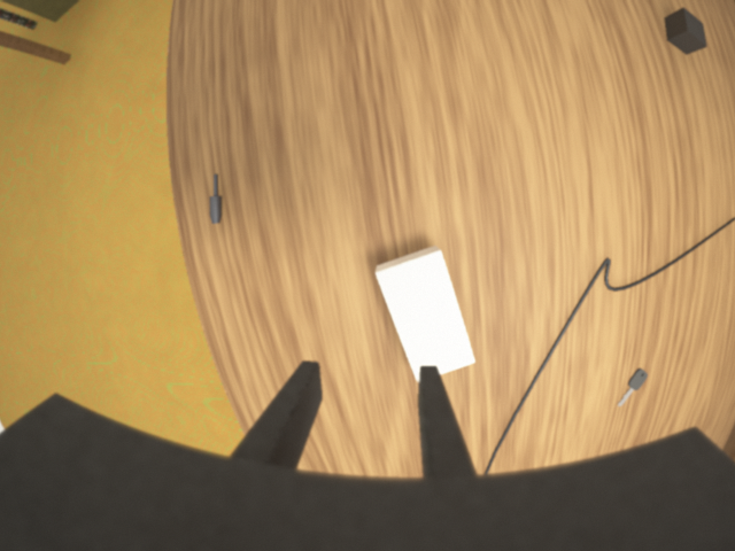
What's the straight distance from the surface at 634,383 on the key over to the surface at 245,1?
21.6 in.
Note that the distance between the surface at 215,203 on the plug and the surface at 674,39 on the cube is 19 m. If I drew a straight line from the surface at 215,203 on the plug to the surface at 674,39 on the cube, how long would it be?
About 19.3 in, going by the photo. Is 19 m a typo?
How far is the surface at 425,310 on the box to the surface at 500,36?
9.2 in.
